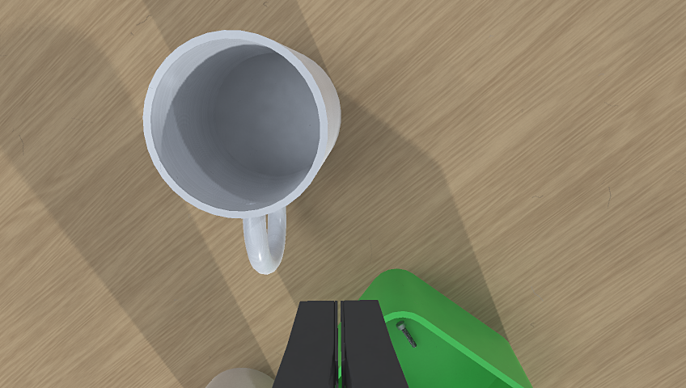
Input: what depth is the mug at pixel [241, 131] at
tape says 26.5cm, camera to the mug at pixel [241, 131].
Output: 26.5cm
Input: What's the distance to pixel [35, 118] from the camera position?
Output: Approximately 27.4cm
